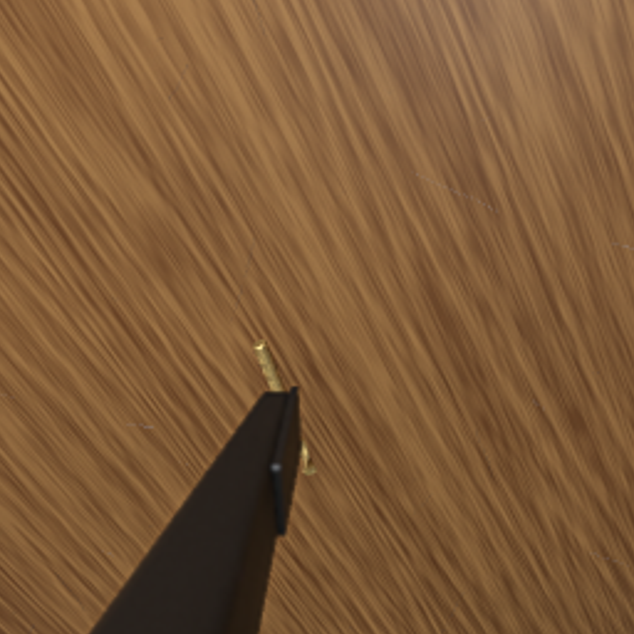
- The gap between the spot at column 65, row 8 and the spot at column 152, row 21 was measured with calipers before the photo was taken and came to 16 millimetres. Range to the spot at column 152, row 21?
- 146 millimetres
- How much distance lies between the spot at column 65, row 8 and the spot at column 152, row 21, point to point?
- 16 millimetres
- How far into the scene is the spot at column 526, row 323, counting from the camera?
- 175 millimetres
